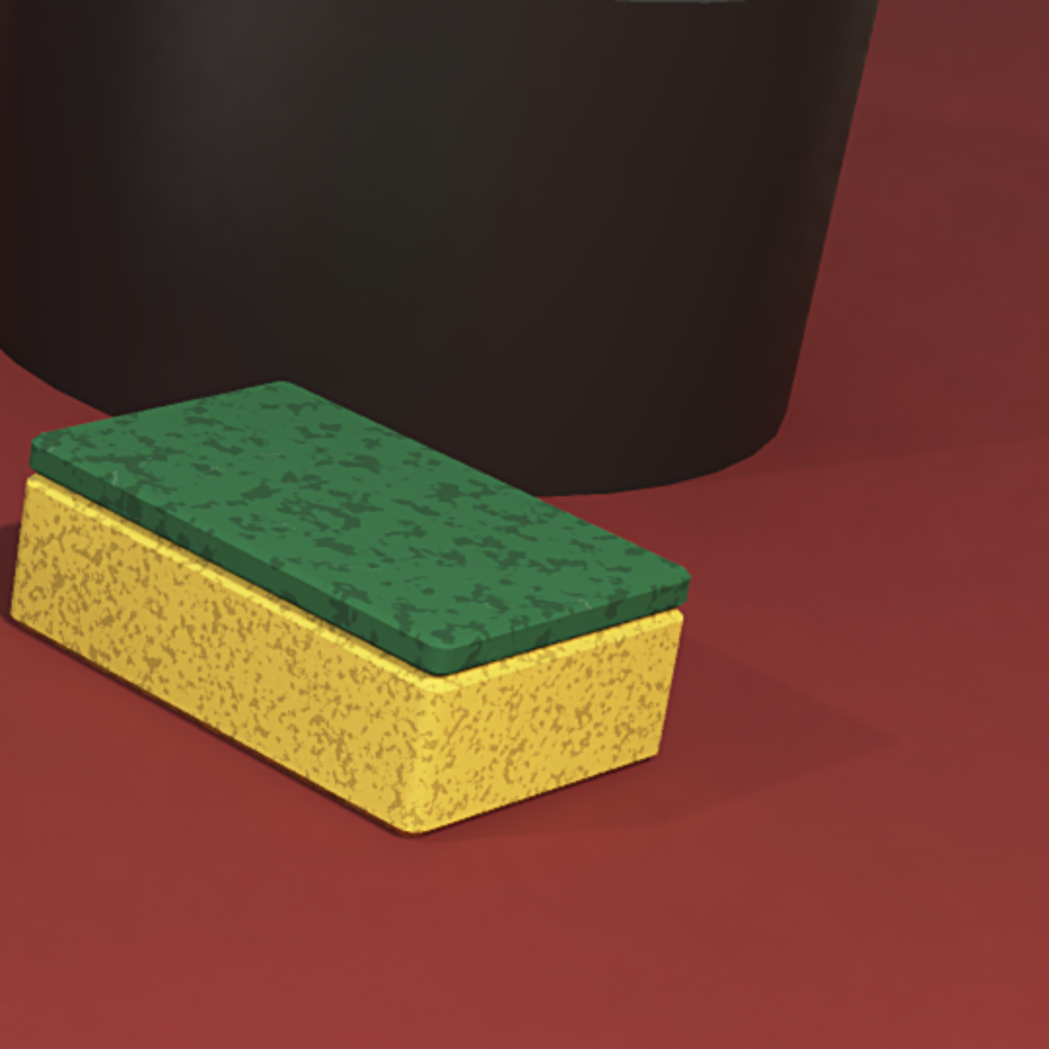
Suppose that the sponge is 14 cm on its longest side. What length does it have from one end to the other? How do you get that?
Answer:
Real size ≈ 14.0 cm (as stated)
So the length is 14.0 cm.
